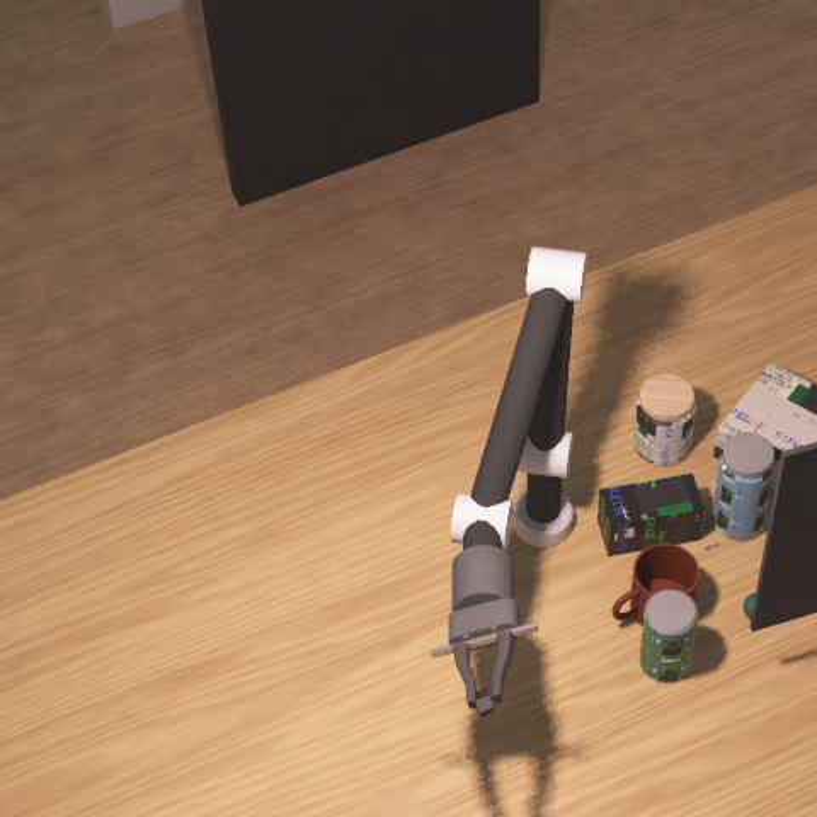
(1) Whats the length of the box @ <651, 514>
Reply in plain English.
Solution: The span of the box @ <651, 514> along its longest direction is 0.4 feet.
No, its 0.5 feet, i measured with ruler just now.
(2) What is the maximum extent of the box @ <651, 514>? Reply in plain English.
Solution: The span of the box @ <651, 514> along its longest direction is 0.5 feet.
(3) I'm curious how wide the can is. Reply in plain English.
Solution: The can has a width of 0.2 feet.
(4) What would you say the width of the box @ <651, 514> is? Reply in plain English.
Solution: Measured across, the box @ <651, 514> comes to 0.3 feet.
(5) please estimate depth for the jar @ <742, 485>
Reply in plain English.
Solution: The jar @ <742, 485> sits 9.1 feet from the camera.
